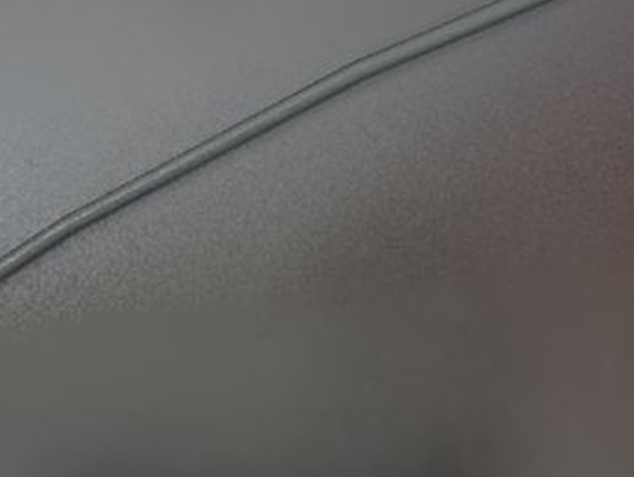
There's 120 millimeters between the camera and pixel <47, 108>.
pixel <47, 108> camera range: 120 millimeters
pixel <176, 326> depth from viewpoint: 114 millimeters
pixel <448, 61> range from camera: 113 millimeters
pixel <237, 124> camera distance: 114 millimeters
